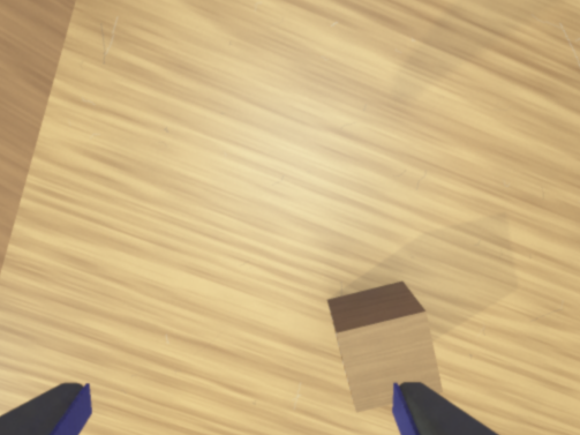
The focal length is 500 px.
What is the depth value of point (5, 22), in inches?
7.4 inches.
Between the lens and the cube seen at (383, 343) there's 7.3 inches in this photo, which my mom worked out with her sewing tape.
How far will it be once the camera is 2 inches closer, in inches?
5.3 inches.
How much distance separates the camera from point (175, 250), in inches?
8.3 inches.
